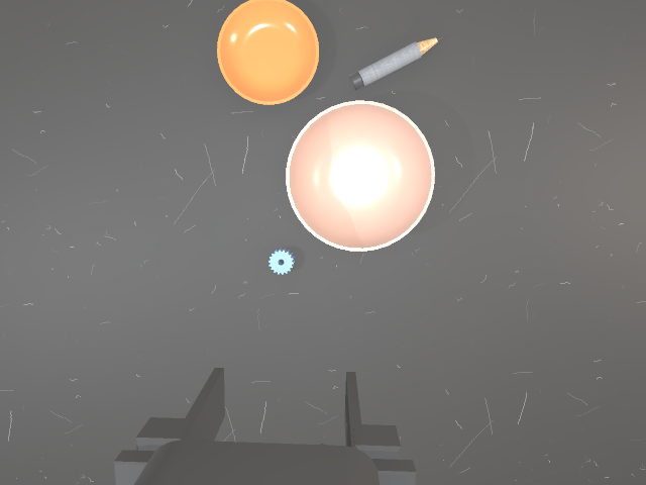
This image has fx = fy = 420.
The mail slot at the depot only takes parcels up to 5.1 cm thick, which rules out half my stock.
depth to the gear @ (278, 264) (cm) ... 44.4
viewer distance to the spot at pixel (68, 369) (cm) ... 47.8
